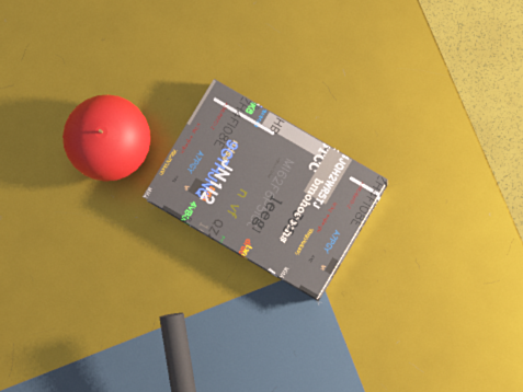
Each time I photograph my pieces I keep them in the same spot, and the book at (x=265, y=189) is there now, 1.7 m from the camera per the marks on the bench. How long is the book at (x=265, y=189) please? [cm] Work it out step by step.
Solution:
Depth = 170.0 cm (given)
Edge pixels: (178, 138), (353, 240)
Apparent size = √((353 − 178)² + (240 − 138)²) = 203 px
Focal length ≈ 2620 px
Real size = depth × apparent size / focal length = 170.0 × 203 / 2620 = 13.2 cm
